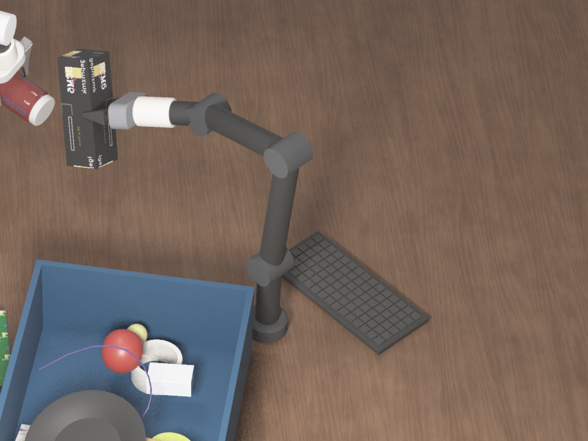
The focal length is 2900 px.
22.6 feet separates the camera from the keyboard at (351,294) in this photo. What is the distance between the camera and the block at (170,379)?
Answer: approximately 21.5 feet
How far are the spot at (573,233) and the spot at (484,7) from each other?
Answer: approximately 2.8 feet
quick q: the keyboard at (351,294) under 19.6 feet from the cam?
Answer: no
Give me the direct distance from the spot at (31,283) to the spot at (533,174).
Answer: approximately 4.5 feet
